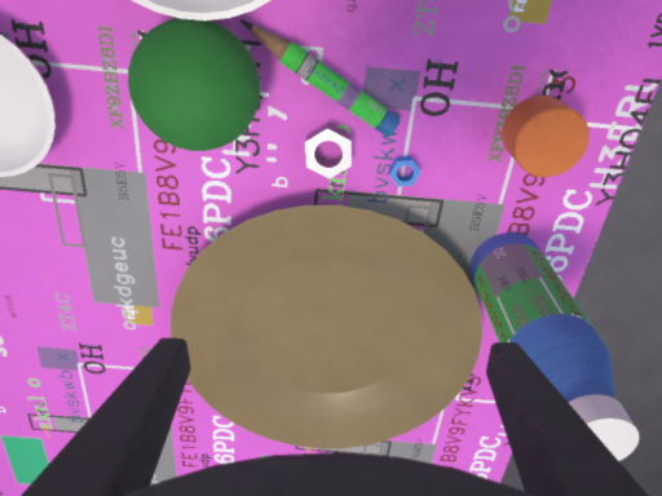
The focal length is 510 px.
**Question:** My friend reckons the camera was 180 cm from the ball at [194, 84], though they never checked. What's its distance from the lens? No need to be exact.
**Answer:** ~22 cm

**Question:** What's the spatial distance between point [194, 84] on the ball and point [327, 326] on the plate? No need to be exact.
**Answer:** ~20 cm

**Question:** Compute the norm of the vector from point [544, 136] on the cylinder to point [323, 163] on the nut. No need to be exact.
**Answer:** ~12 cm

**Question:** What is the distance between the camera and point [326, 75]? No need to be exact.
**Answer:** ~27 cm

